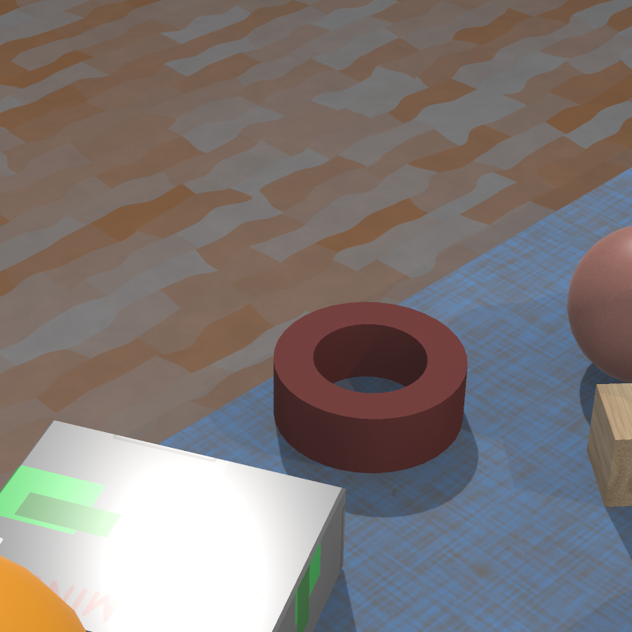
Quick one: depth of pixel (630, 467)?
~42.6 centimeters
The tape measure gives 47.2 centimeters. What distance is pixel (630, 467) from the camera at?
47.2 centimeters
